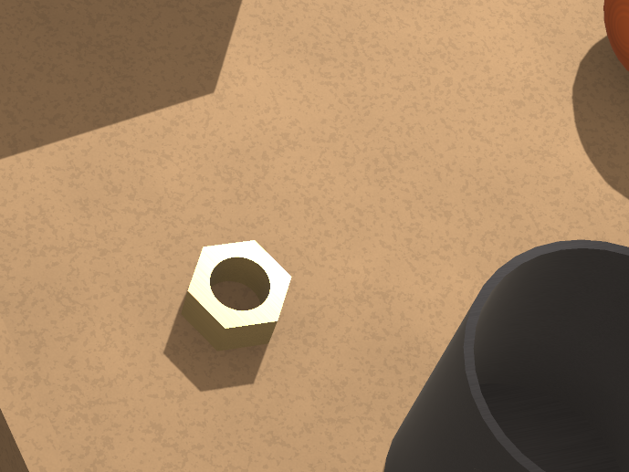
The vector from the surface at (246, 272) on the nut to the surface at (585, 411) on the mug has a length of 13 cm.
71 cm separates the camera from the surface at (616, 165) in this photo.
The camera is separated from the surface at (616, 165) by 71 cm.
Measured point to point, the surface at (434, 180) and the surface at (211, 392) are 13 cm apart.
